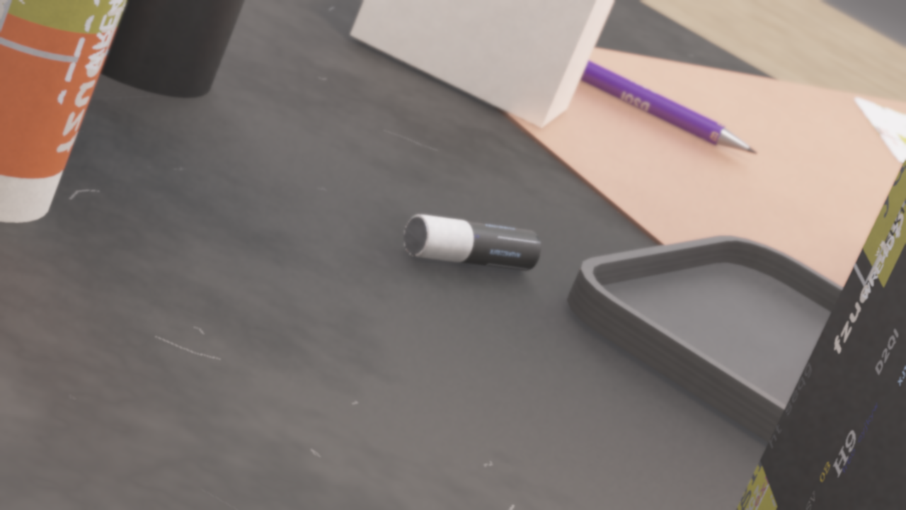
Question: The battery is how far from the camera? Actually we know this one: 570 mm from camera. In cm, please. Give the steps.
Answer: Depth = 57.0 cm (from the question)
Answer: 57.0 cm
